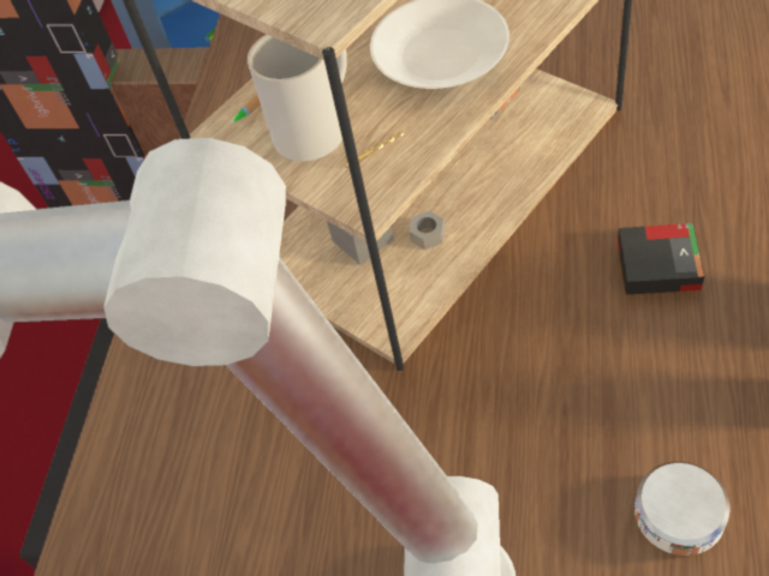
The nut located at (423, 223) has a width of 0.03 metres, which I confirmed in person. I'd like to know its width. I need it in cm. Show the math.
True span = 3.0 cm (your figure)
Answer: 3.0 cm
